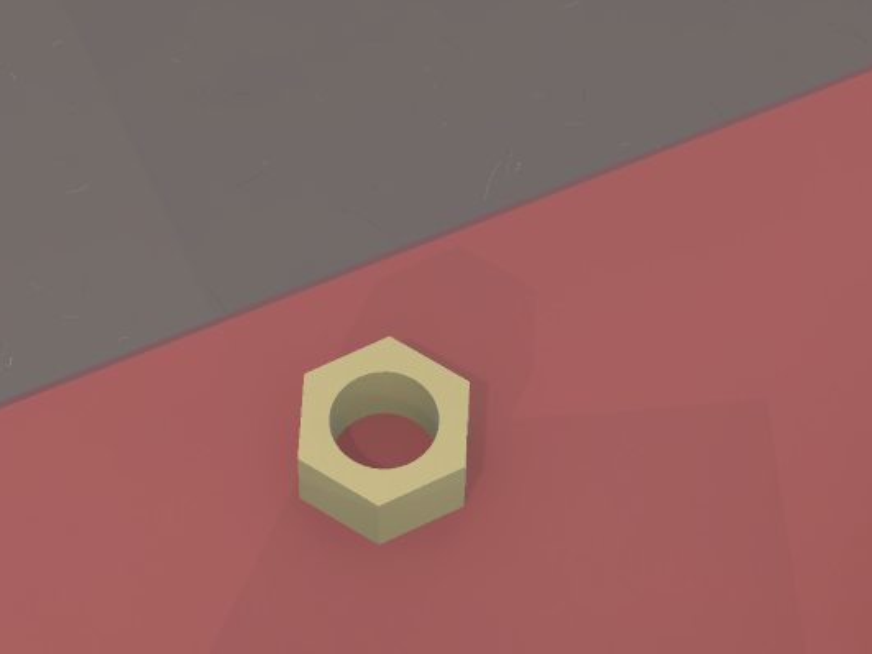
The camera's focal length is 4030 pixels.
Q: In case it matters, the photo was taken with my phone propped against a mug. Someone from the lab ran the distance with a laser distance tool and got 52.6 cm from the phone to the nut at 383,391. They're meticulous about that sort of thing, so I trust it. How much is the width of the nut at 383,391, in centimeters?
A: 2.2
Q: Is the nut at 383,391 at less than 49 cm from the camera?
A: No
